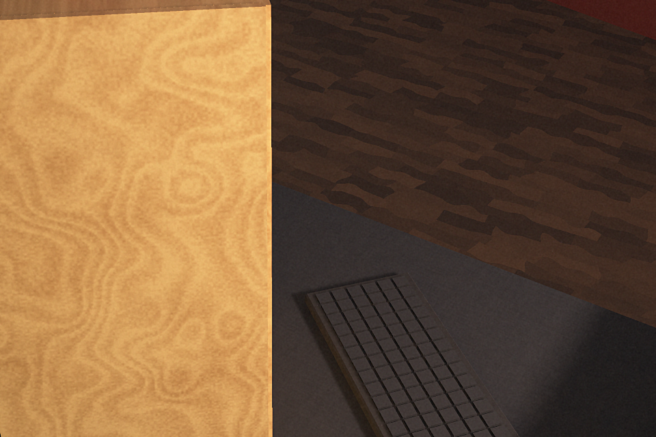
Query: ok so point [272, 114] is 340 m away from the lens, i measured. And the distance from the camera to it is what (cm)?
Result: Roughly 341.5 centimeters. The 340 m figure must have the wrong number or unit.
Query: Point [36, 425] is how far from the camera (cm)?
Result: approx. 78.2 centimeters
